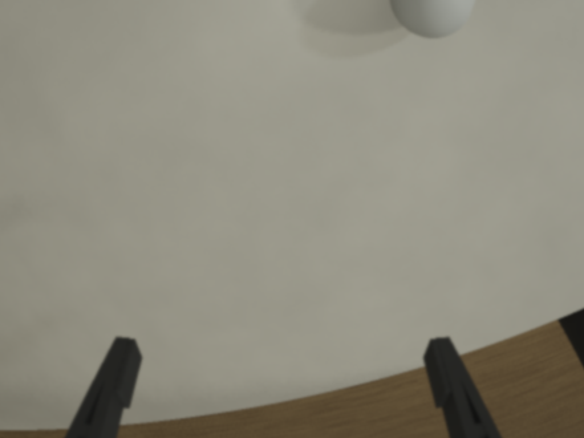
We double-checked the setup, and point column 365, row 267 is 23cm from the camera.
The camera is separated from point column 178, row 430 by 185cm.
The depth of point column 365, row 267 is 23cm.
